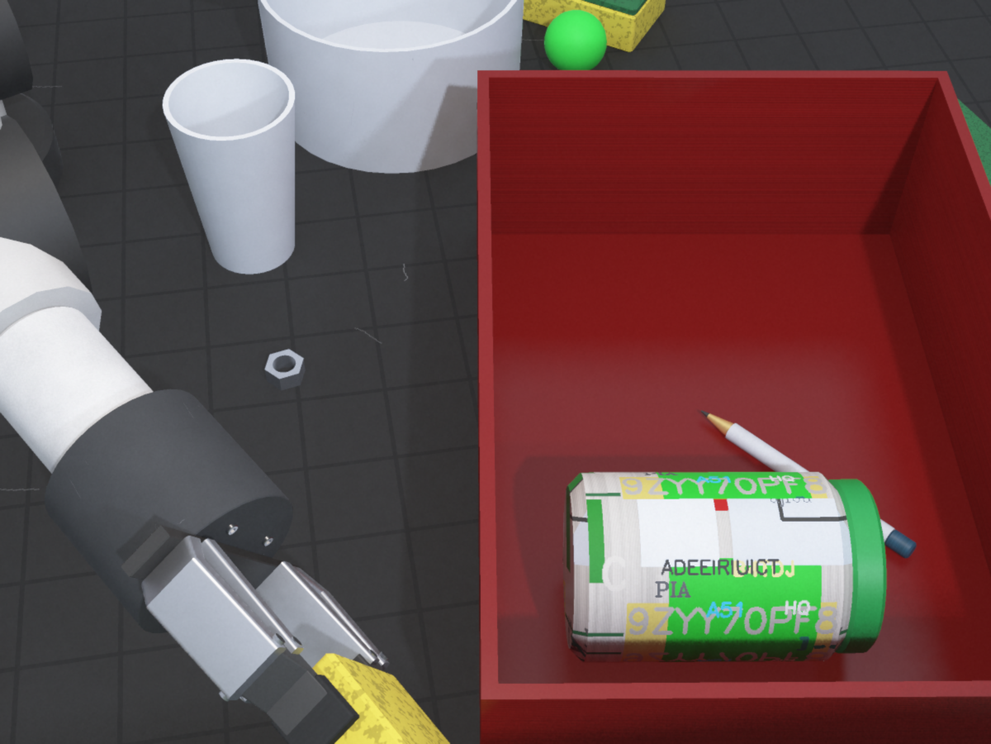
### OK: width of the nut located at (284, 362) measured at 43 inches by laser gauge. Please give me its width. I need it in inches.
It looks closer to 0.9 inches, so I'd double-check that 43 inches.

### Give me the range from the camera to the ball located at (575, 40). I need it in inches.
about 36 inches

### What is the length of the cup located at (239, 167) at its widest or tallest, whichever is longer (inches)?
about 4.8 inches

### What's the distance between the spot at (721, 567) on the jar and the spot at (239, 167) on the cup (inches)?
about 13.5 inches

